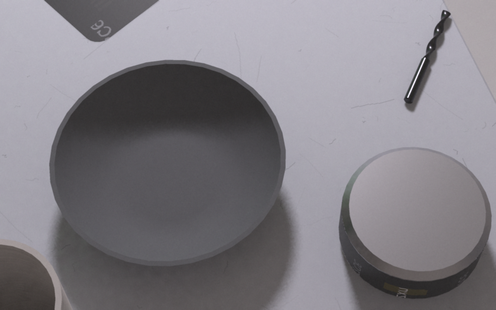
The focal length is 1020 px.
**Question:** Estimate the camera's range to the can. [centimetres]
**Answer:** 57.3 cm.

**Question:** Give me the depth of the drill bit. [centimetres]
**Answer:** 66.2 cm.

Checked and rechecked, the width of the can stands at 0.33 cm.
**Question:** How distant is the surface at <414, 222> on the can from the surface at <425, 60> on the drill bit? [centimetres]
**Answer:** 13.5 cm.

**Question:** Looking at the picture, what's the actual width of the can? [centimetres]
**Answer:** About 8.4 cm, going by the photo. Is 0.33 cm a typo?

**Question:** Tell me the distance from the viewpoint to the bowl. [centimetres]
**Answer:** 63 cm.

